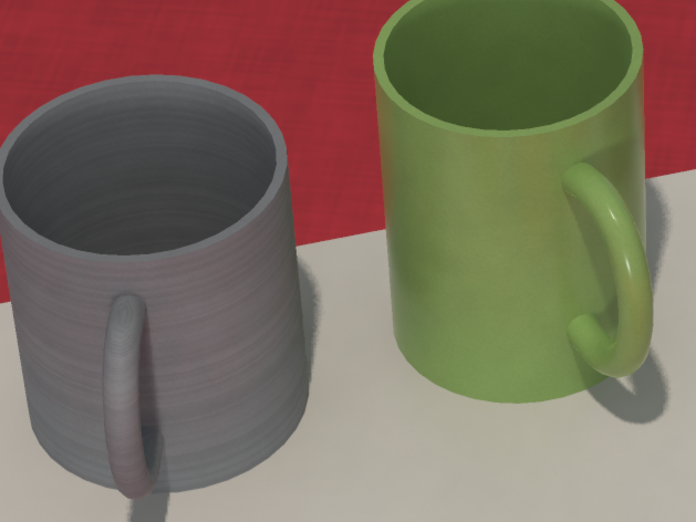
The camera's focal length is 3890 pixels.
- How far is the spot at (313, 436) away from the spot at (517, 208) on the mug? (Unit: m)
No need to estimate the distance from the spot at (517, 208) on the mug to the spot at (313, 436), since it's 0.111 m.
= 0.111
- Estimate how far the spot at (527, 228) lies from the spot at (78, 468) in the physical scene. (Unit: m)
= 0.169
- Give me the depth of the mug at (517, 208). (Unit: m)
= 1.242
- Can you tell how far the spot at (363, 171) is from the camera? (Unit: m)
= 2.131
